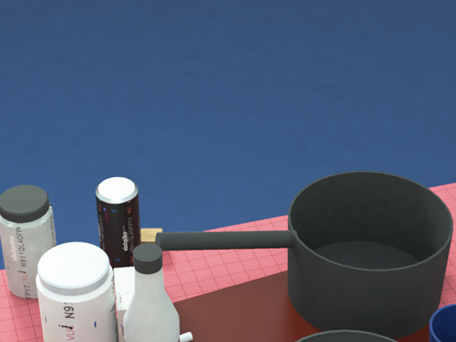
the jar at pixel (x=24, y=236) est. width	0.07 m
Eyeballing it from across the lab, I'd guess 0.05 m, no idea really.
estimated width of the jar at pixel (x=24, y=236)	0.07 m
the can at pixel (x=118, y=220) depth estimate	1.43 m
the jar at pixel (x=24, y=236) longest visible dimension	0.15 m
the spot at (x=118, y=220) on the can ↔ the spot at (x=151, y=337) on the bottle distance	0.26 m
